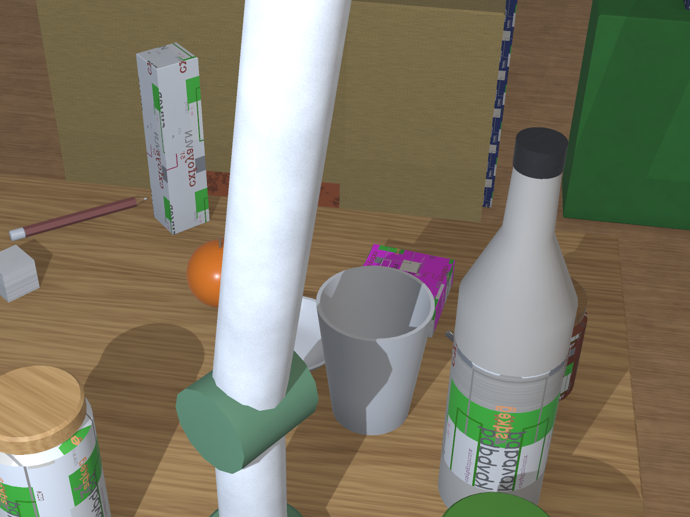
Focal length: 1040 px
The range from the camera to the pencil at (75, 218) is 1.04 m.
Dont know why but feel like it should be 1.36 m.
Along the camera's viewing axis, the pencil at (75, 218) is 1.04 m out.
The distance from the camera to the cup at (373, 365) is 0.76 m.
